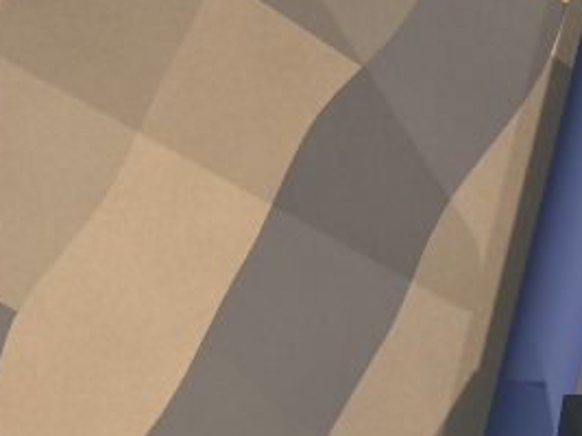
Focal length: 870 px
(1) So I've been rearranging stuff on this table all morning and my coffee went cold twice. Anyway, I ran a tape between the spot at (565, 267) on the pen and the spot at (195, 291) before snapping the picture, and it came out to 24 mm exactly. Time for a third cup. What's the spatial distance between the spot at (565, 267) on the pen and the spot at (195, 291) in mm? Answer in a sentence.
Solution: It comes to 24 millimeters.
